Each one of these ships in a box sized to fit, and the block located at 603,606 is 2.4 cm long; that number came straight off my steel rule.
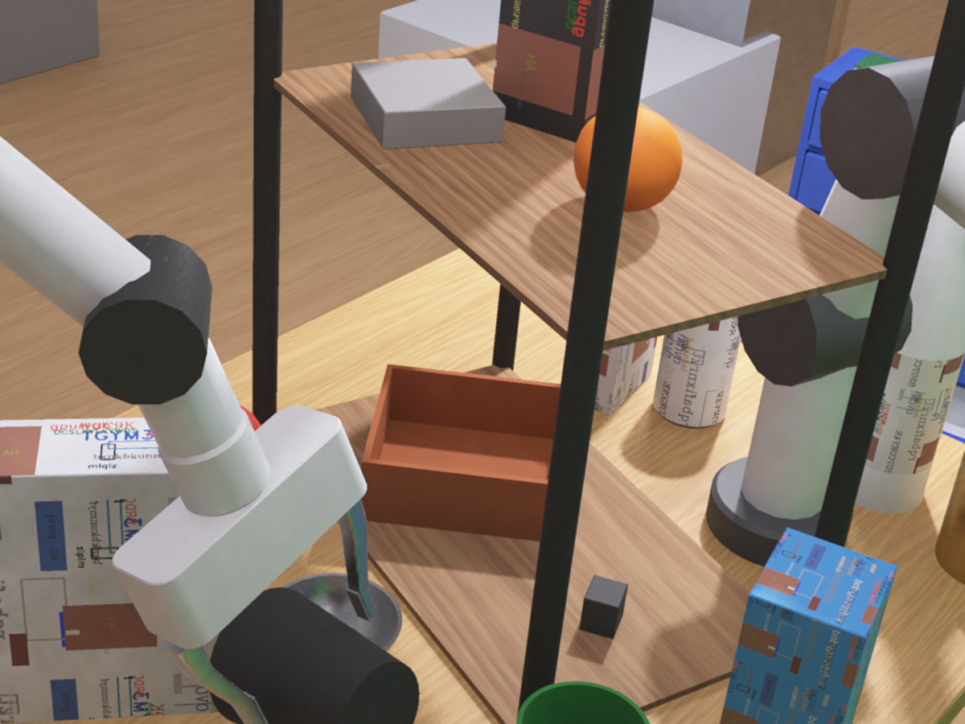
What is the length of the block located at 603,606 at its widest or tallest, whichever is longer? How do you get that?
Real span = 2.4 cm, as given
No estimate is needed, so the answer is 2.4 cm.
